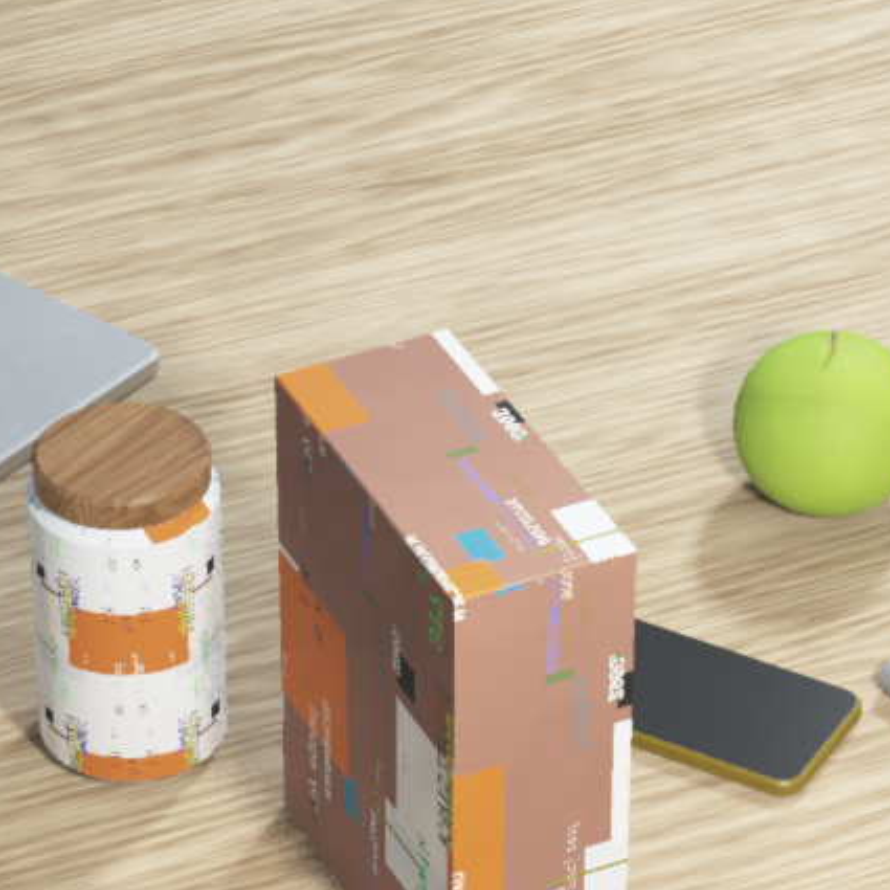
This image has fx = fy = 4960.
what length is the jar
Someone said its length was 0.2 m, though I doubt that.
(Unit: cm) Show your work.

Depth ≈ 199.4 cm
Edge pixels: (120, 402), (132, 781)
Apparent span = √((132 - 120)² + (781 - 402)²) = 379 px
Actual span = depth × apparent span / focal length = 199.4 × 379 / 4960 = 15.2 cm
